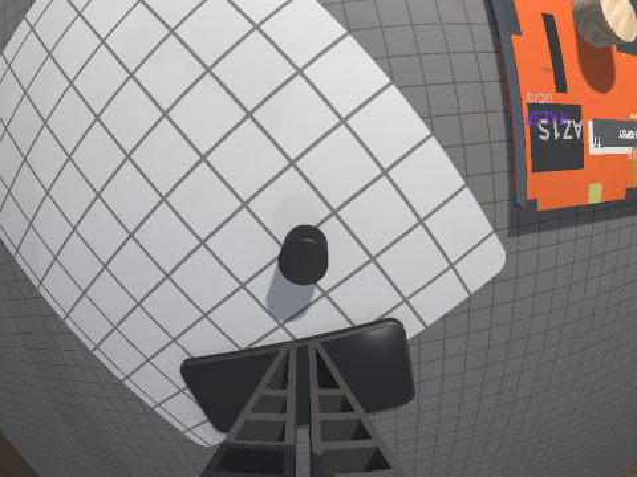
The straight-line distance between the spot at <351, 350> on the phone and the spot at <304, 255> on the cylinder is 8 centimetres.
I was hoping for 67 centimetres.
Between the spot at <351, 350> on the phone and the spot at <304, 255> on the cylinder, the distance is 8 centimetres.
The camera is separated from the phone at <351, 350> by 20 centimetres.
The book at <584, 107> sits 14 centimetres from the camera.
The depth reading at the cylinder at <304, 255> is 16 centimetres.
